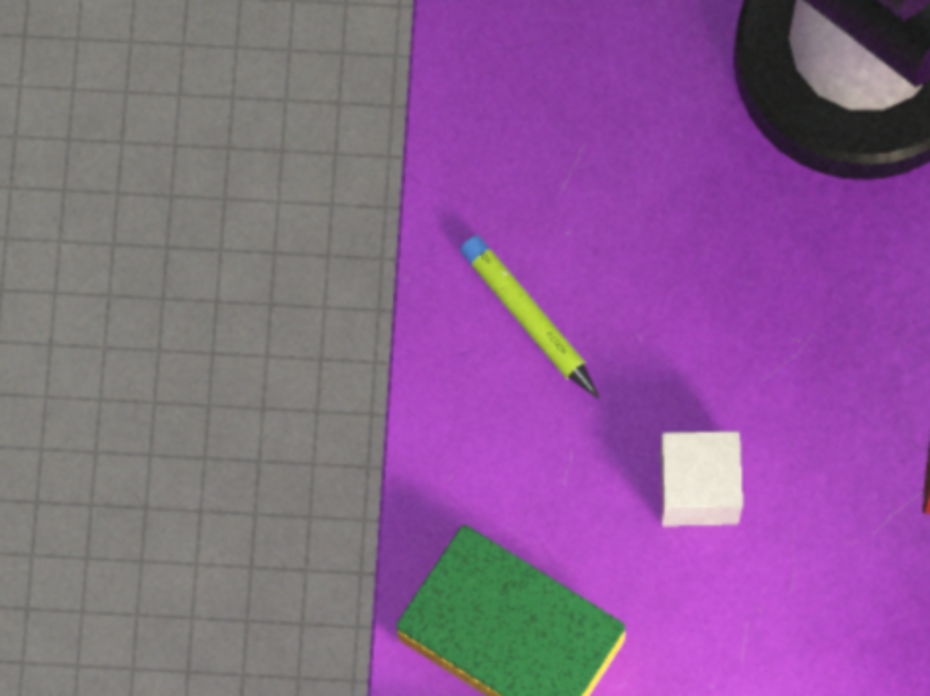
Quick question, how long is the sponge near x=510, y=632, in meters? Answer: 0.1 meters.
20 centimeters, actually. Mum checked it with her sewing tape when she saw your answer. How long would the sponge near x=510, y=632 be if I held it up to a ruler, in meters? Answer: 0.2 meters end to end.
